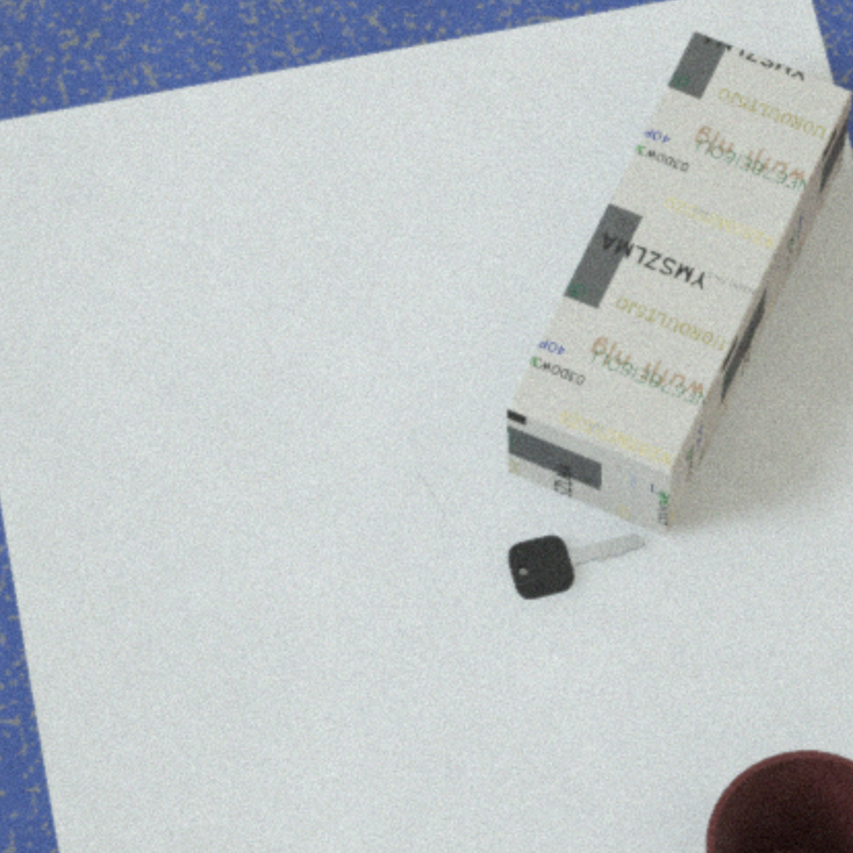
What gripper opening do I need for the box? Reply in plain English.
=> Close to 0.08 m.
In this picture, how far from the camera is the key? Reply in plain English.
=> 1.45 m, roughly.
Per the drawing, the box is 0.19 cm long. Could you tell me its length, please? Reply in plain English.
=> Roughly 0.19 m. The 0.19 cm figure must have the wrong number or unit.
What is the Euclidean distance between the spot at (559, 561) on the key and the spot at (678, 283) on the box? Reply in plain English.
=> roughly 0.12 m
